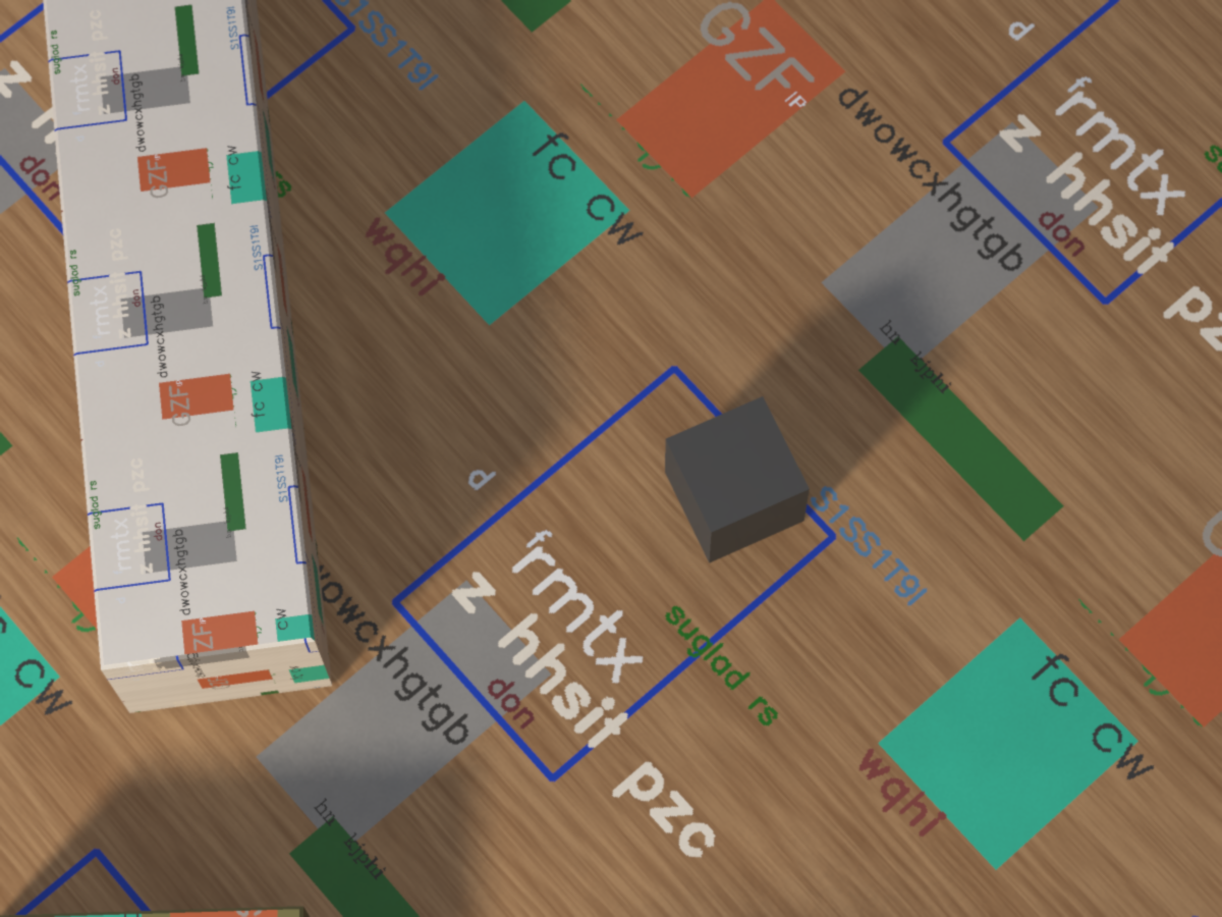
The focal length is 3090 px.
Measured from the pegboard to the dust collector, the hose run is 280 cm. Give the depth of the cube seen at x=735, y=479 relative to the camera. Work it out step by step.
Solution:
Physical size ≈ 3.0 cm
Endpoints: (680, 504), (791, 454)
Size in the image = √((791 − 680)² + (504 − 454)²) = 122 px
Distance = focal length × physical size / size in the image = 3090 × 3.0 / 122 = 76.0 cm
